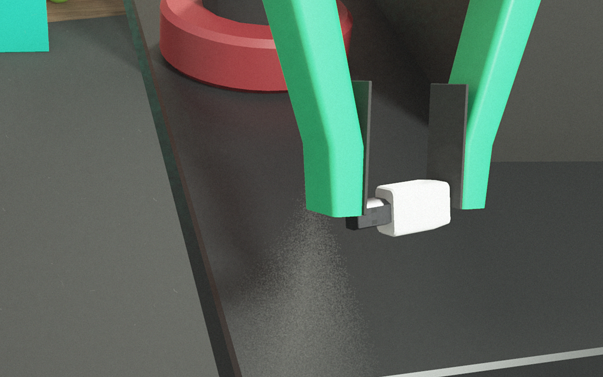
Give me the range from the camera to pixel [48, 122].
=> 1824mm
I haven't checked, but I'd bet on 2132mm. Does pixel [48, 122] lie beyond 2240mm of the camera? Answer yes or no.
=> no
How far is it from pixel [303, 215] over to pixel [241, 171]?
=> 47mm
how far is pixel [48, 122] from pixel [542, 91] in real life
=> 1554mm
